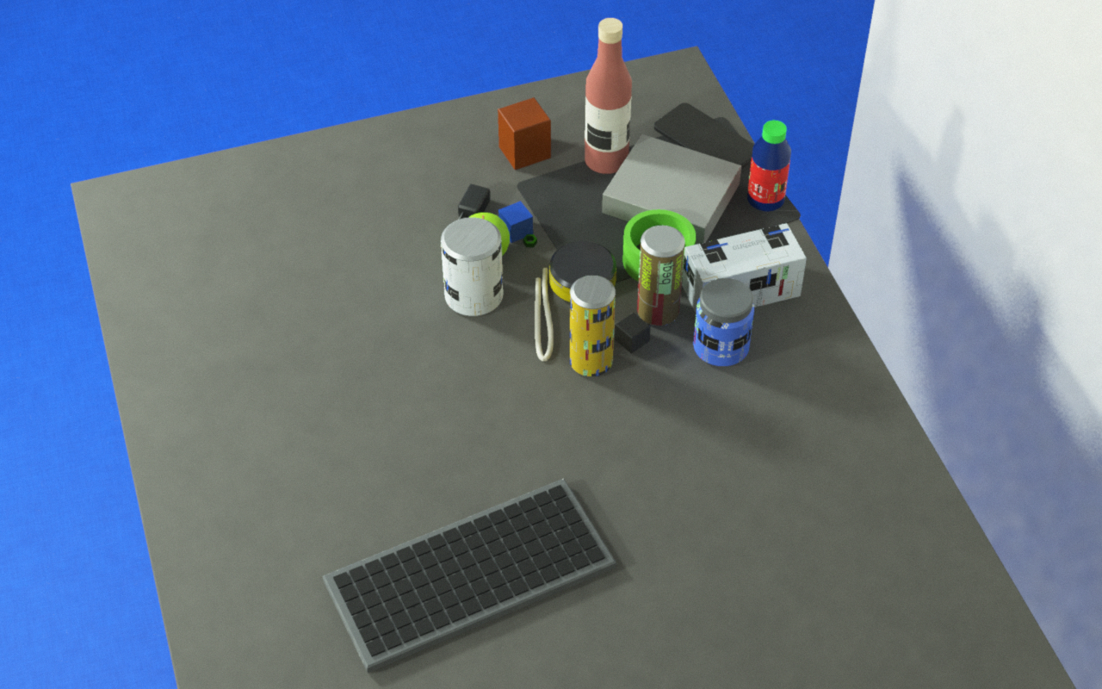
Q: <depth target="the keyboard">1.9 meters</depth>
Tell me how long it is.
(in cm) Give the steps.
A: Depth = 190.0 cm (your figure)
Opposite edges: (344, 624), (590, 520)
Apparent size = √((590 - 344)² + (624 - 520)²) = 267 px
Focal length ≈ 1730 px
Physical size = depth × apparent size / focal length = 190.0 × 267 / 1730 = 29.3 cm
